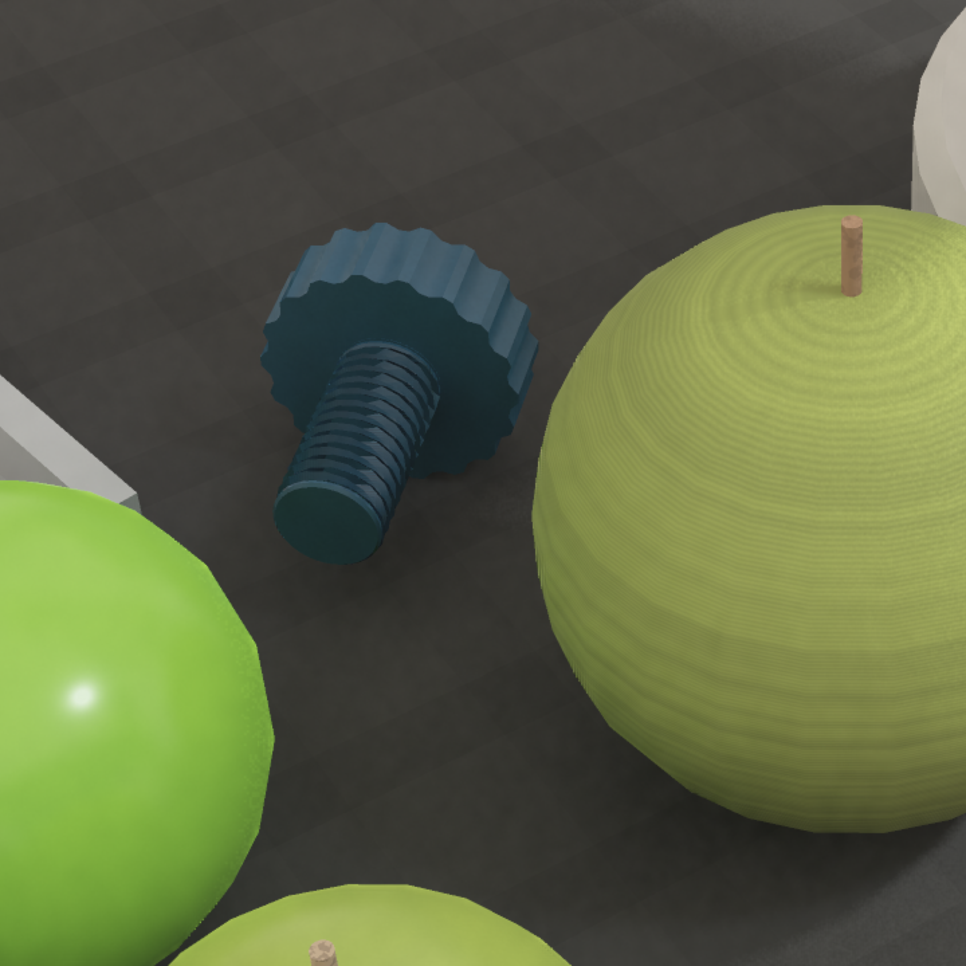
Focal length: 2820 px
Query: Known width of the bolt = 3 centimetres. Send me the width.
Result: 3 centimetres
